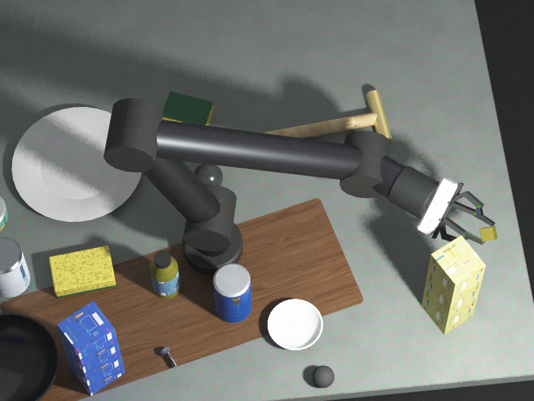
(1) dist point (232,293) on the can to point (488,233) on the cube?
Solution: about 0.46 metres
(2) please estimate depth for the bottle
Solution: about 2.83 metres
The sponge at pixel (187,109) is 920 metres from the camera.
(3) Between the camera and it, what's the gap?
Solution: I think there's been a mix-up: it looks like 3.06 metres, not 920 metres.
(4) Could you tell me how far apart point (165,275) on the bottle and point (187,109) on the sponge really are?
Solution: about 0.38 metres
